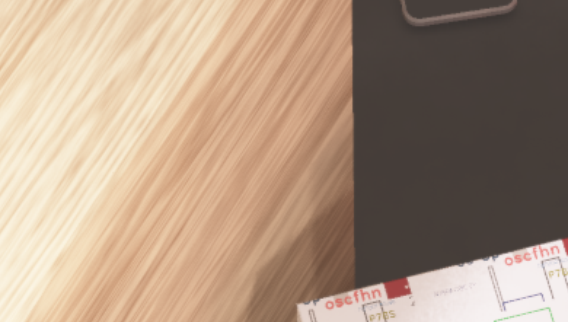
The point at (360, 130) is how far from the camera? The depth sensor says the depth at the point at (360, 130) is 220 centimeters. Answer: 220 centimeters
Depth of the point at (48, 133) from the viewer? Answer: approximately 160 centimeters
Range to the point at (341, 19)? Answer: approximately 181 centimeters
